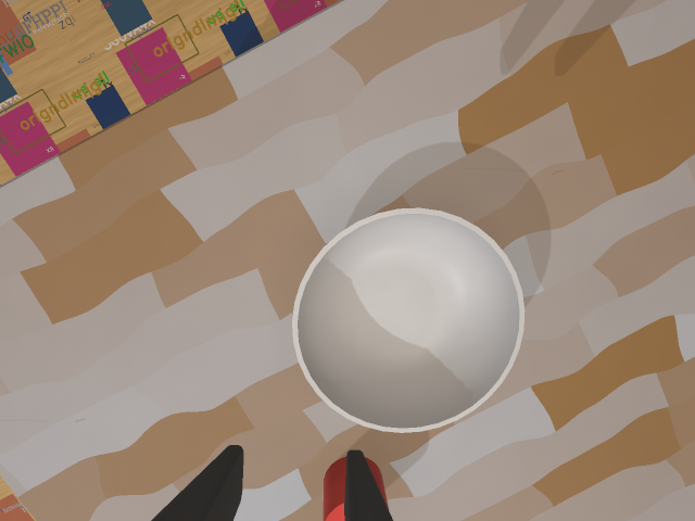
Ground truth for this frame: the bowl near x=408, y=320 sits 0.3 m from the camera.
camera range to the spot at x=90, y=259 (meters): 0.283
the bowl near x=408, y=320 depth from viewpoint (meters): 0.3
